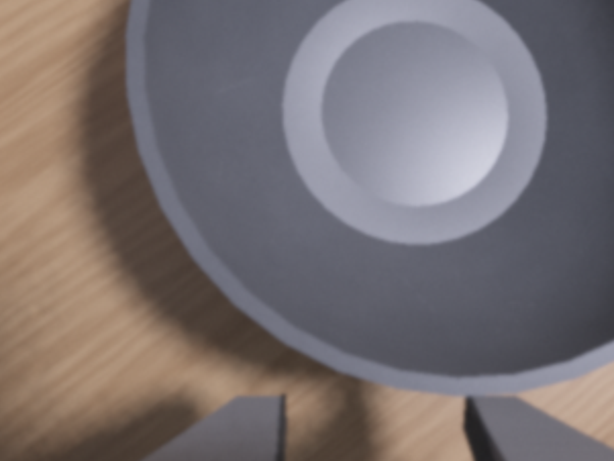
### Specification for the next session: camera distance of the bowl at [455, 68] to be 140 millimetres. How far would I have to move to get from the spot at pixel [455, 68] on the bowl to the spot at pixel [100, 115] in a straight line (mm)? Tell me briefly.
About 84 millimetres apart.

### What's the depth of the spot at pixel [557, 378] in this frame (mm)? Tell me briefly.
Depth: 112 millimetres.

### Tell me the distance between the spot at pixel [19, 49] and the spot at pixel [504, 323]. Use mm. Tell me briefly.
Roughly 124 millimetres in a straight line.

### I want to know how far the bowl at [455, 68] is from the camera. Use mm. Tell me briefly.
158 millimetres, roughly.

